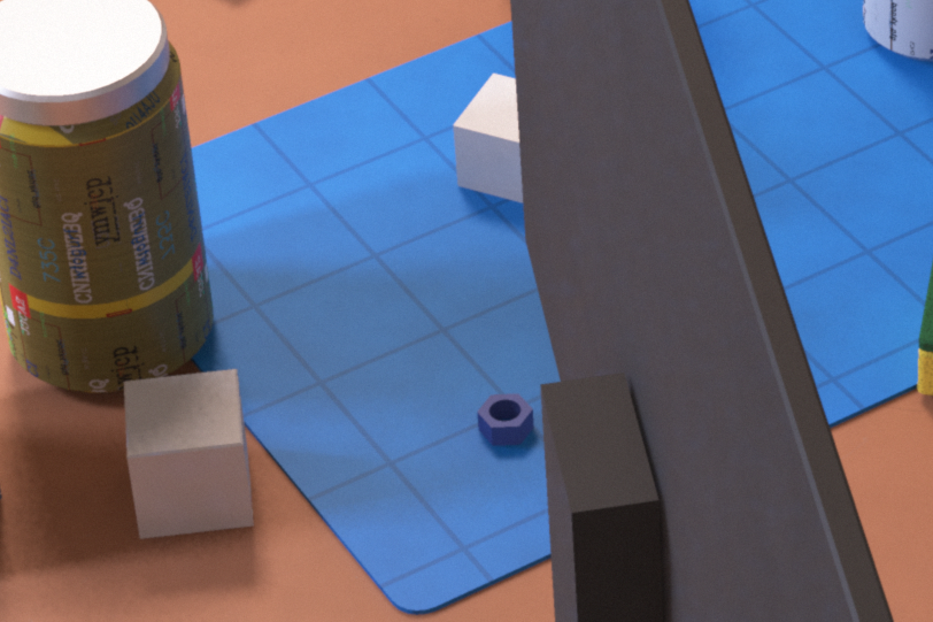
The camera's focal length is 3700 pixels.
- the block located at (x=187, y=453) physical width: 5 cm
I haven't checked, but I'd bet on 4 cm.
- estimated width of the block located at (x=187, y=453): 5 cm
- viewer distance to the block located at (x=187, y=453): 141 cm
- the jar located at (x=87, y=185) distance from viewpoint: 143 cm
